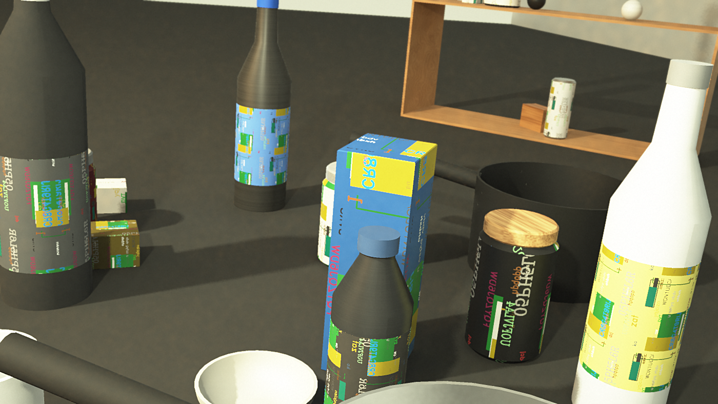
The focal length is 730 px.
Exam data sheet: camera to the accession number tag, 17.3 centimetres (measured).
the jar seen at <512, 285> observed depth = 67 centimetres
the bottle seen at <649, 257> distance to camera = 56.1 centimetres
